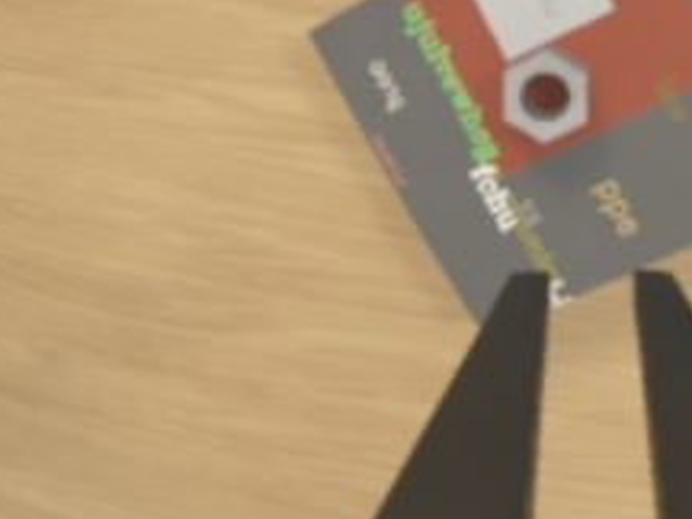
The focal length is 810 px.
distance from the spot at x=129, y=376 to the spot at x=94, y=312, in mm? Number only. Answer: 36
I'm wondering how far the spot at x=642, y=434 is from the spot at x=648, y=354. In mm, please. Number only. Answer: 237
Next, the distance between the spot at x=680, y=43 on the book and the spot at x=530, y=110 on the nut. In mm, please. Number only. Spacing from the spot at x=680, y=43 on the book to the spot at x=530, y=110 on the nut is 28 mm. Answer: 28
